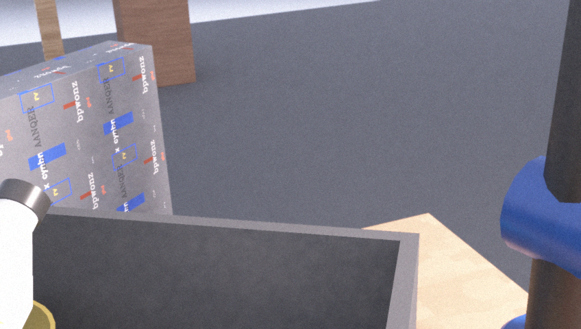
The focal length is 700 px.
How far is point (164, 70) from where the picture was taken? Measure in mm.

3553 millimeters from the camera.

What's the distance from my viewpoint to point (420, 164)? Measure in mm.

Point (420, 164) sits about 2577 millimeters away.

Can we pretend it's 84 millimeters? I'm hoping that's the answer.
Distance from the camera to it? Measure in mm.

Somewhere near 2577 millimeters.

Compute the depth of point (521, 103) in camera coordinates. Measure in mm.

3136 millimeters, roughly.

